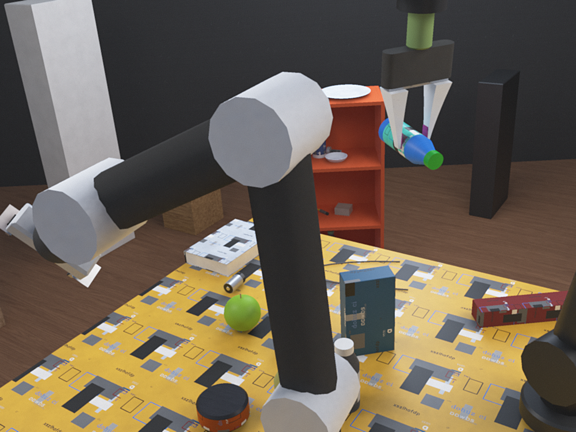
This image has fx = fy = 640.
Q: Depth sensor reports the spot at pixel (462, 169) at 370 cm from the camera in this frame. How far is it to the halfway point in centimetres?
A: 185 cm
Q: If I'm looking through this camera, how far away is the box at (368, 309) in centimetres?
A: about 97.5 cm
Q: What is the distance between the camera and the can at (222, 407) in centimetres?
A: about 87.9 cm
